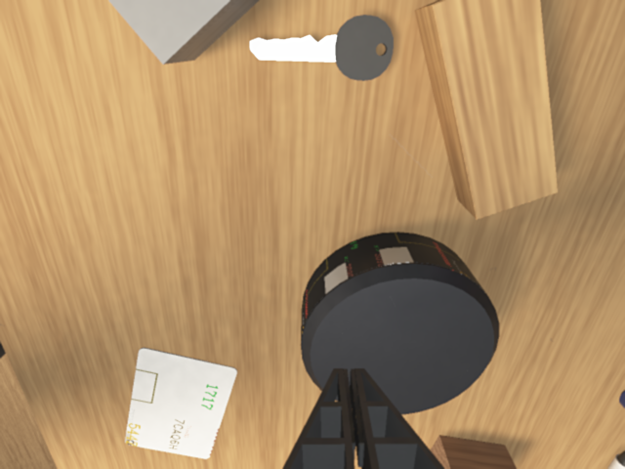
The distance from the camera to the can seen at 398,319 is 14.7 centimetres.
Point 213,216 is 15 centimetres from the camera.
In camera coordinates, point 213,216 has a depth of 15 centimetres.
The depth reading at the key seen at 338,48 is 12 centimetres.
